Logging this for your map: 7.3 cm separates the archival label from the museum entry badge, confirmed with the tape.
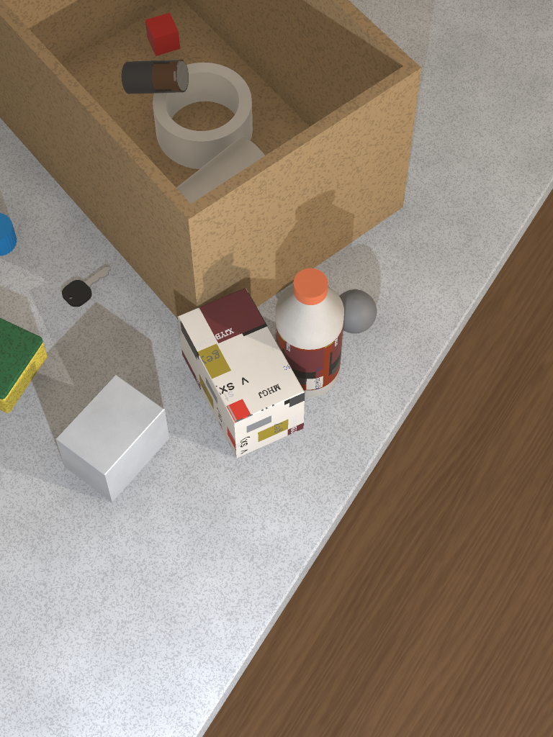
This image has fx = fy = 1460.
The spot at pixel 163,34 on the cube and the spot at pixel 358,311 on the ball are 40 cm apart.
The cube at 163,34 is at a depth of 156 cm.
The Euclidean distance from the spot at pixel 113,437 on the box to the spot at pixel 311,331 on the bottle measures 20 cm.
